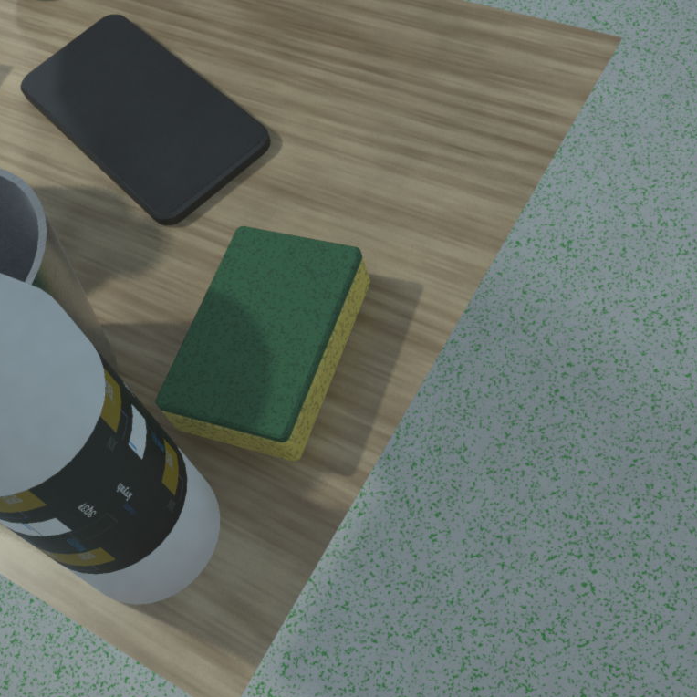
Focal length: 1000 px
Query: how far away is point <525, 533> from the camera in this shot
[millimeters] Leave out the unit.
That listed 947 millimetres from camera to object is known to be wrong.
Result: 1188
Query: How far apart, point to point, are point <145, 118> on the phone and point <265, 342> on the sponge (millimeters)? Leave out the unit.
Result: 167
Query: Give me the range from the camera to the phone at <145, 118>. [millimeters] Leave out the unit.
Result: 502
